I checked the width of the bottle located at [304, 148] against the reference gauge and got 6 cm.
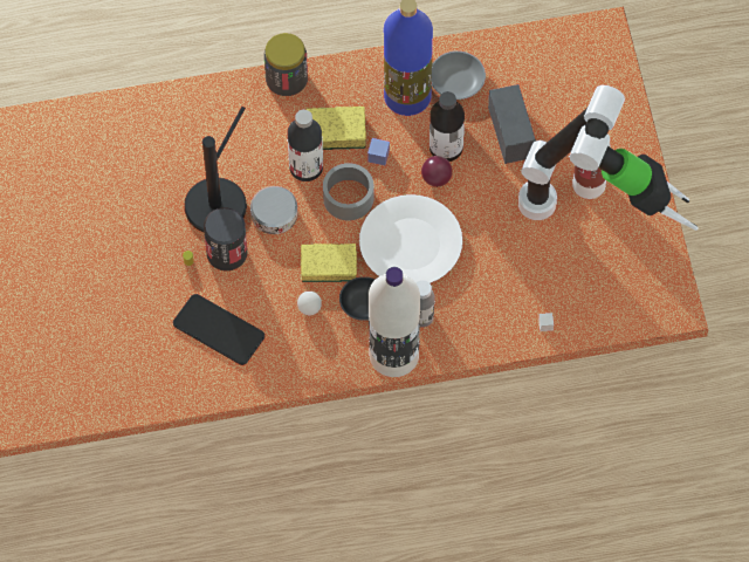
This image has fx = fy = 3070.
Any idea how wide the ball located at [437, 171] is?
5 cm
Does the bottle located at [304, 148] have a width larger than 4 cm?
yes
